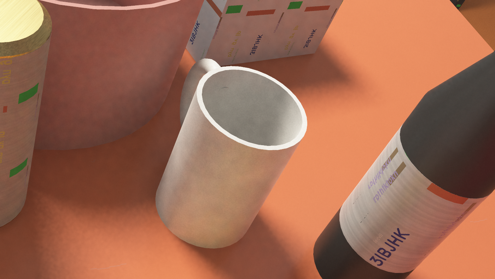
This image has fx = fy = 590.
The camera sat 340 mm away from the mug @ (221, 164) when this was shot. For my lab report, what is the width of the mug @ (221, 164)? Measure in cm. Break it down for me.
Distance = 34.0 cm (your figure)
Opposite edges: (174, 144), (282, 172)
Apparent span = √((282 − 174)² + (172 − 144)²) = 112 px
Physical span = distance × apparent span / focal length = 34.0 × 112 / 590 = 6.5 cm
